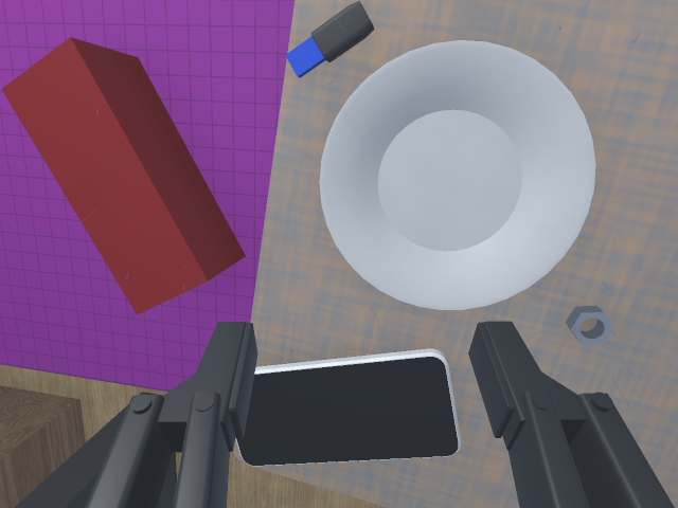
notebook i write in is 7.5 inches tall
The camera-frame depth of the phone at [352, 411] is 11.1 inches.
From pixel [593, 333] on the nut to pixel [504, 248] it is 2.9 inches.
